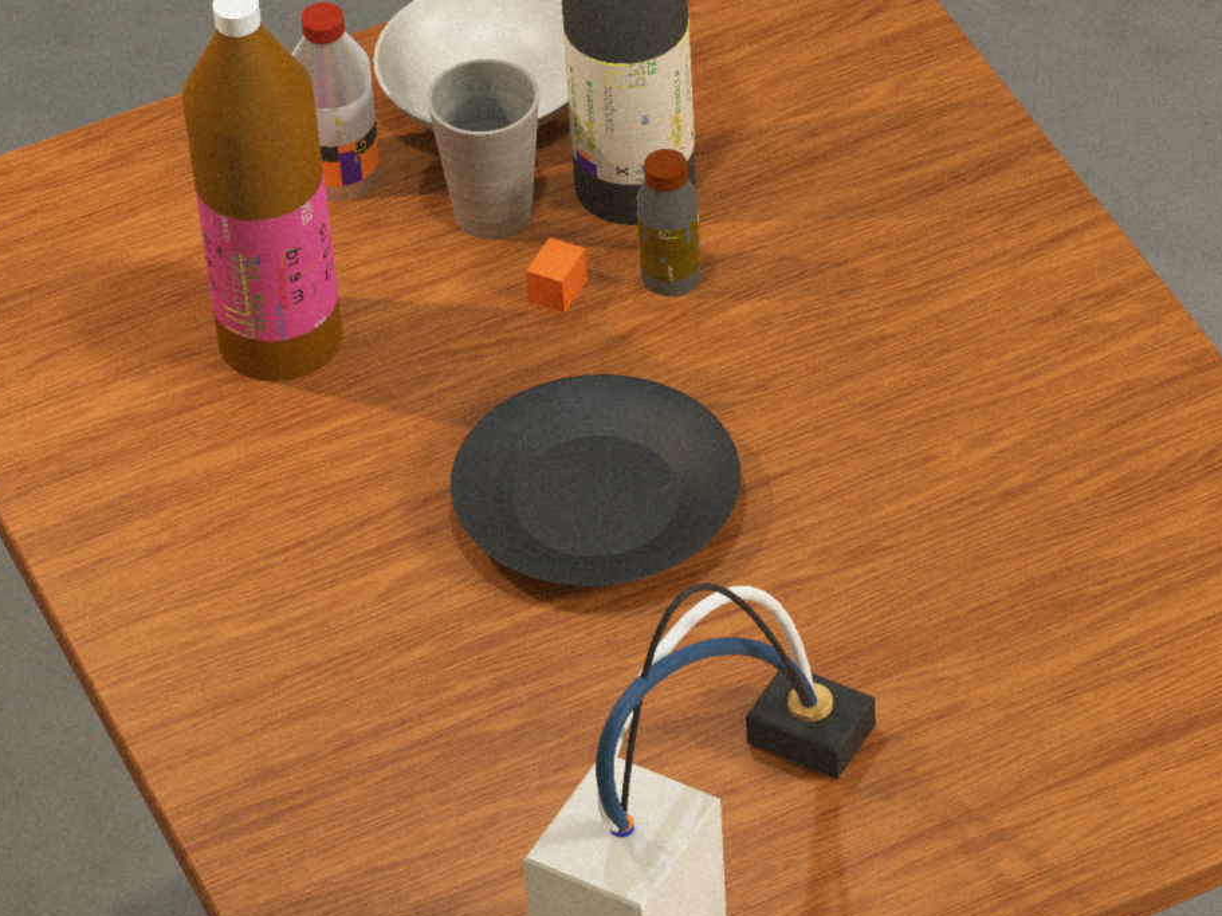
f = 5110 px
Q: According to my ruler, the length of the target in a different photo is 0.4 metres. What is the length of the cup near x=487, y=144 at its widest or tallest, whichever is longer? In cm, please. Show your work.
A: Distance: about 364.2 cm
Endpoints: (482, 59), (482, 238)
Size in pixels = 238 - 59 = 179 px
Actual size = distance * size in pixels / focal length = 364.2 * 179 / 5110 = 12.8 cm
